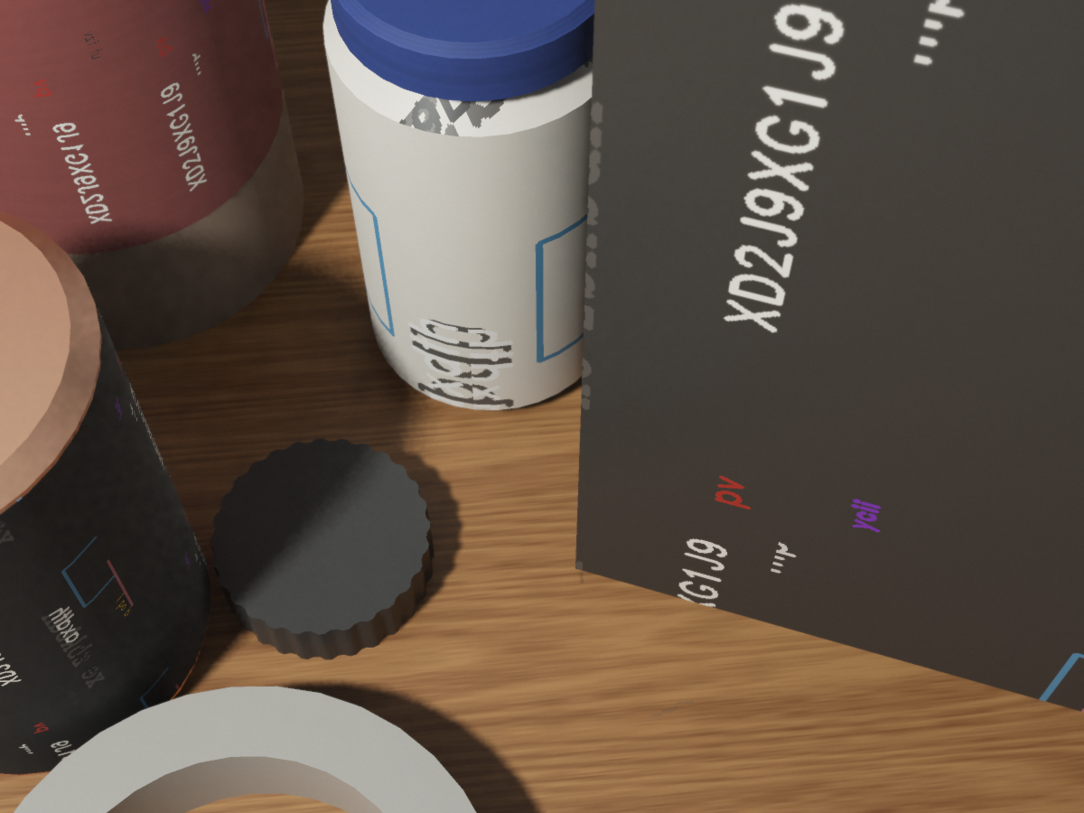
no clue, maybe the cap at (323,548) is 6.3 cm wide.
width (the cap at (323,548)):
4.8 cm
